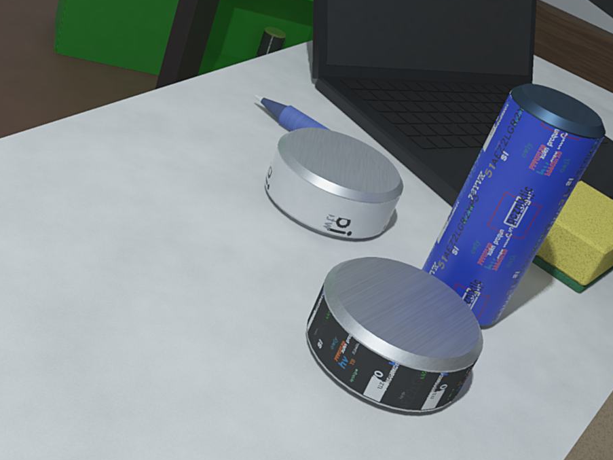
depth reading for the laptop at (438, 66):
805 millimeters
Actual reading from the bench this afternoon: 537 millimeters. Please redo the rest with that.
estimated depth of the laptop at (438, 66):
537 millimeters
